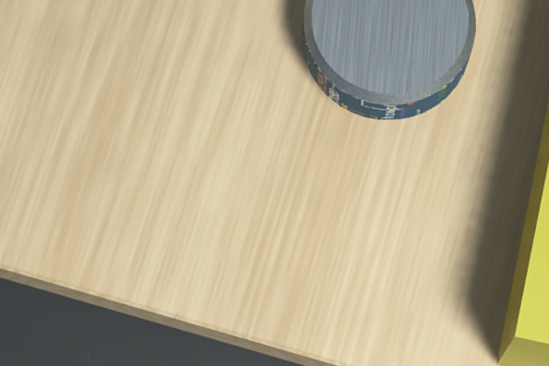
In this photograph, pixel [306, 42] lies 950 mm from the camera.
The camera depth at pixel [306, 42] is 950 mm.
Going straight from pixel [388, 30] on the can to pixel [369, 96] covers 35 mm.
